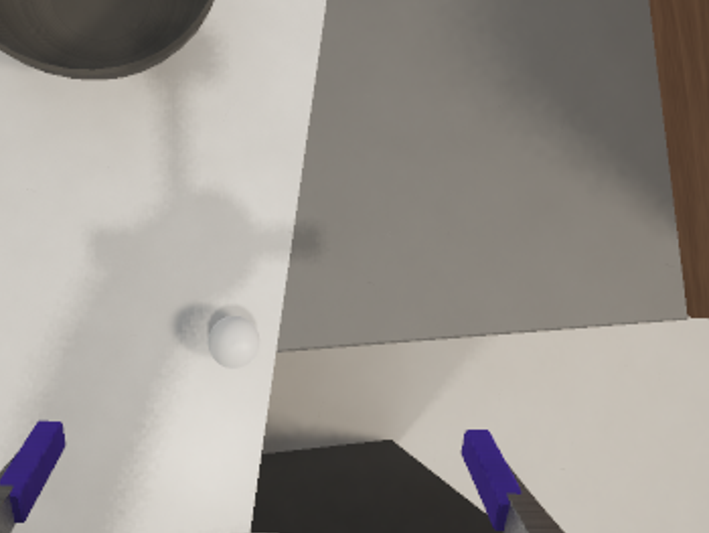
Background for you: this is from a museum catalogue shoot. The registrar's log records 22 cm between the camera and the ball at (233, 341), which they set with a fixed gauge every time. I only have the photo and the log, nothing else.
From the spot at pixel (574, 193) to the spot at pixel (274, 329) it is 18.1 cm.
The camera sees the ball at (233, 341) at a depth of 22 cm.
